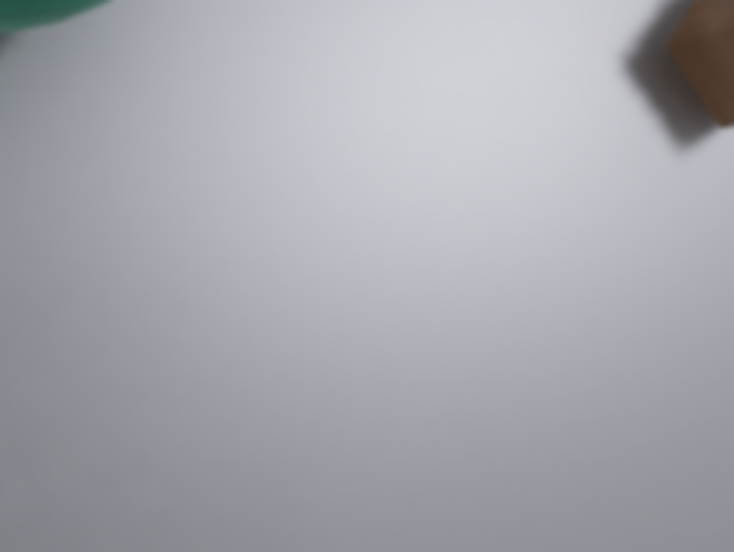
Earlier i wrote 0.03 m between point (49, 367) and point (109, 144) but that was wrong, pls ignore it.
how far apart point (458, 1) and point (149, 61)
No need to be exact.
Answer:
0.07 m.
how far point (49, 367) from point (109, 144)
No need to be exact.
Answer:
0.04 m.
